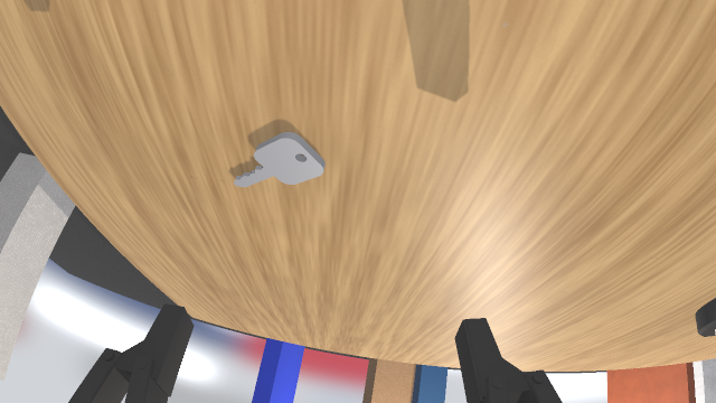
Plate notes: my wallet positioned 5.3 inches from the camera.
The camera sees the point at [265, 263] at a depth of 8 inches.
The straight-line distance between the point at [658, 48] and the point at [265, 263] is 8.2 inches.
